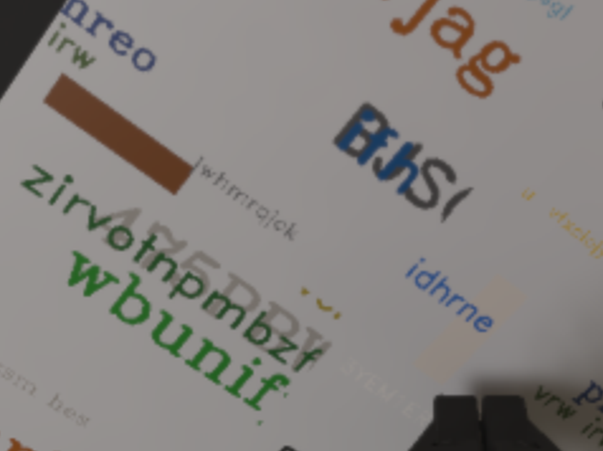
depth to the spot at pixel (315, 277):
0.125 meters
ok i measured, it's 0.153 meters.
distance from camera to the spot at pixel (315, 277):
0.153 meters
